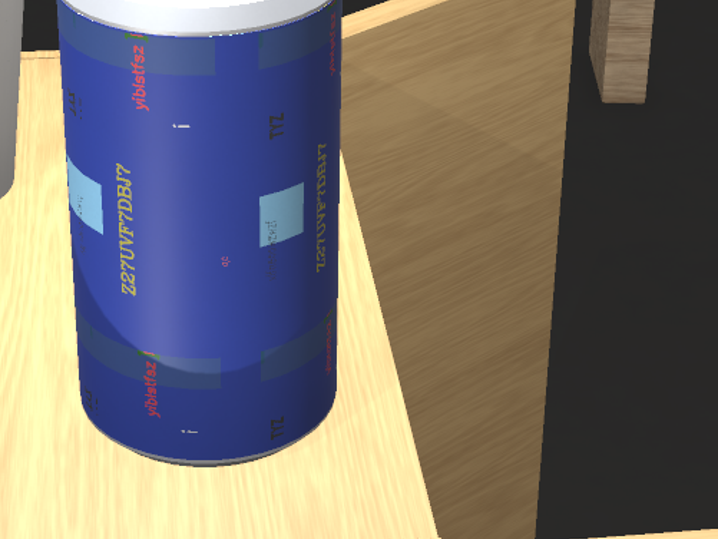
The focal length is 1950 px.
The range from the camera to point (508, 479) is 90cm.
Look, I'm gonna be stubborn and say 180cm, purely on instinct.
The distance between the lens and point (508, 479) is 90cm.
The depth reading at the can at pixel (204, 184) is 44cm.
